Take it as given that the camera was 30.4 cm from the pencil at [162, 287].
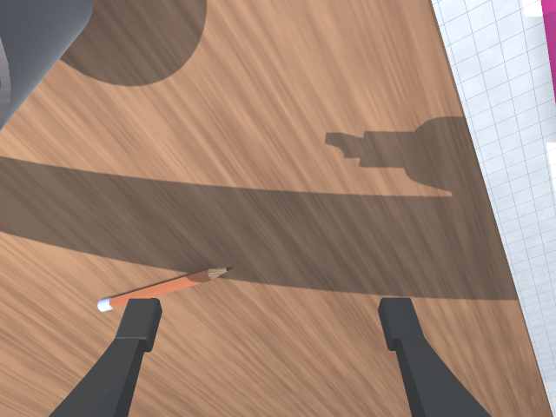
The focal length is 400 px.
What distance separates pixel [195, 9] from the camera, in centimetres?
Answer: approximately 19.2 cm
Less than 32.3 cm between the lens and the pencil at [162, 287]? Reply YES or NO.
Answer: YES
